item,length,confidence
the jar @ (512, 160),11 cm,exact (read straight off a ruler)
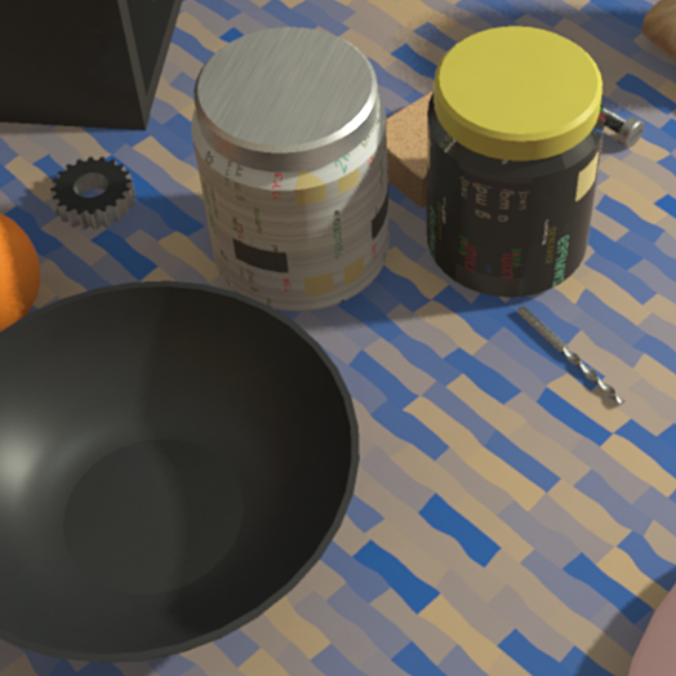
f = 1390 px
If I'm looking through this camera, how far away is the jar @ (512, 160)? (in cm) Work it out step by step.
Real span = 11.0 cm (from the question)
Opposite edges: (516, 26), (516, 296)
Span in pixels = 296 - 26 = 270 px
Distance from the camera = focal length * real span / span in pixels = 1390 * 11.0 / 270 = 56.6 cm
